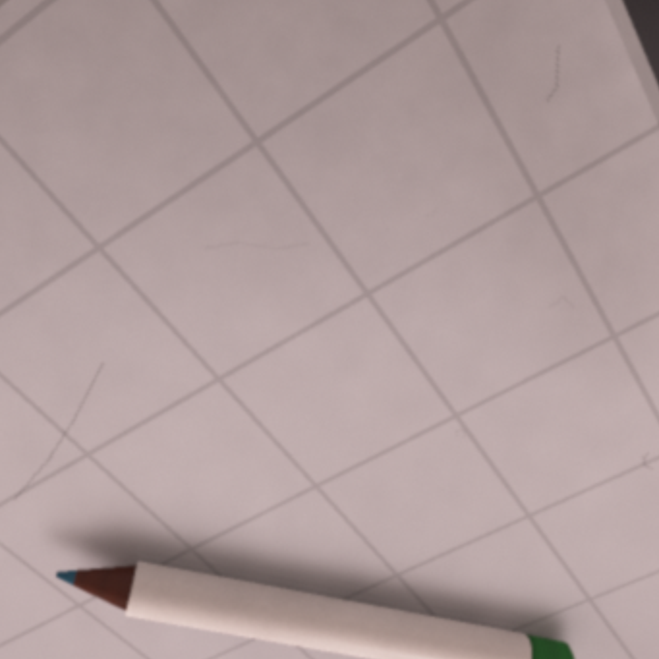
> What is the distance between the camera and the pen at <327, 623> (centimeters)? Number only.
13.9
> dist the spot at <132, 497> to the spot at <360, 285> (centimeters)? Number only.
5.2
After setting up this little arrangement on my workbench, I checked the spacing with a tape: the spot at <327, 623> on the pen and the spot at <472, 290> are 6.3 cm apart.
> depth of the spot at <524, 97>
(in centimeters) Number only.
10
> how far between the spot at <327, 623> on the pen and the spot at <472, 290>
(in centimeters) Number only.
6.3
